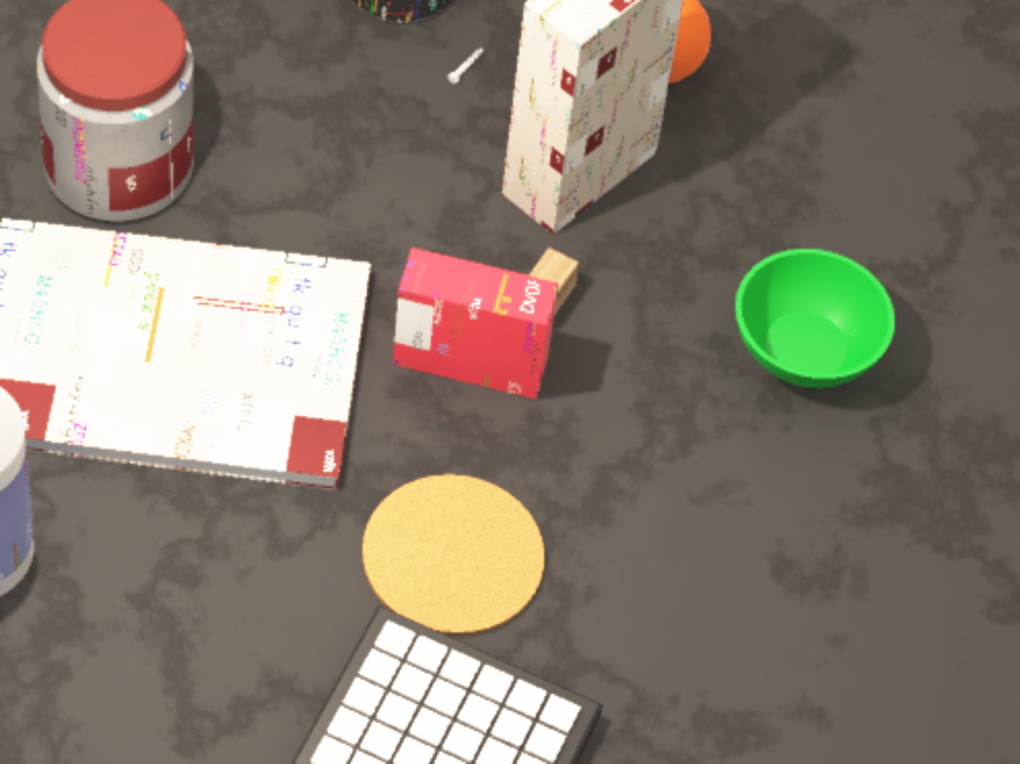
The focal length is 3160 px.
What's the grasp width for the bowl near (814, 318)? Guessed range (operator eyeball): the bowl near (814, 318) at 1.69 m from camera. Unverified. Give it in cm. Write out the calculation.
Distance ≈ 179.8 cm
Edges: (738, 318), (893, 318)
Size in pixels = 893 − 738 = 155 px
Actual size = distance × size in pixels ÷ focal length = 179.8 × 155 ÷ 3160 = 8.8 cm
